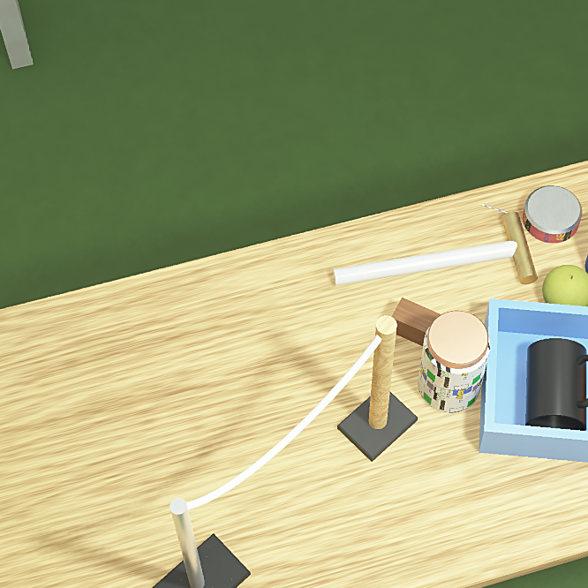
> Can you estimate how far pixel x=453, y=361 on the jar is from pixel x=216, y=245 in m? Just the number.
1.29
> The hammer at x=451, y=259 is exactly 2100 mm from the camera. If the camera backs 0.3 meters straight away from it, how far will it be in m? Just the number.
2.4
